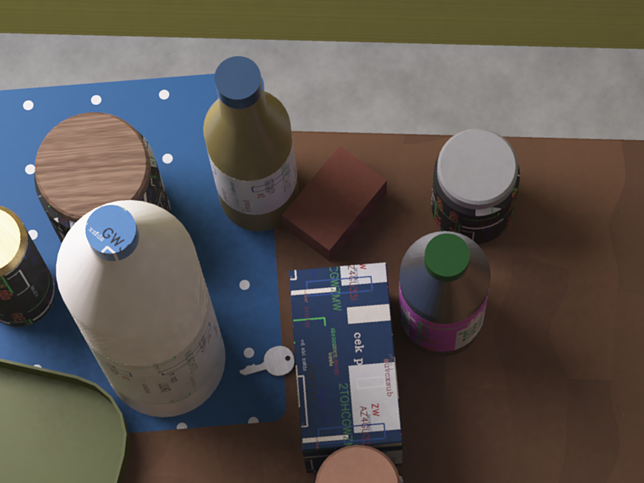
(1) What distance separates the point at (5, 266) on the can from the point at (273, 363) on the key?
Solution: approx 0.22 m
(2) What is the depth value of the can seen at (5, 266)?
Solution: Close to 1.38 m.
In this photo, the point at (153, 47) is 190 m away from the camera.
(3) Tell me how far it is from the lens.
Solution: It looks closer to 2.27 m, so I'd double-check that 190 m.
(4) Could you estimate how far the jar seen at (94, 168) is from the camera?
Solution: 1.41 m from the camera.
